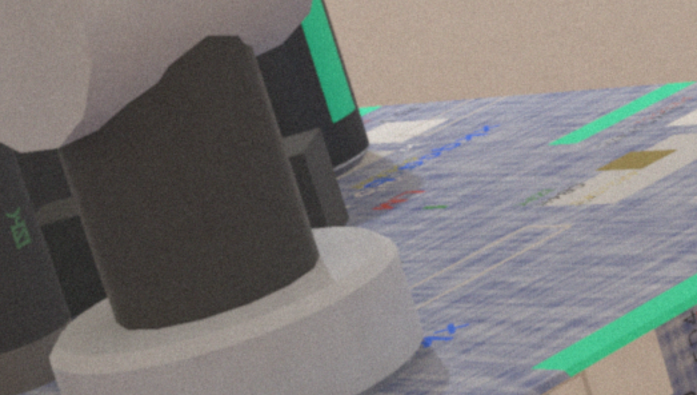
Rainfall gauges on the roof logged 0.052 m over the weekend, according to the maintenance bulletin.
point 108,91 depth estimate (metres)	0.721
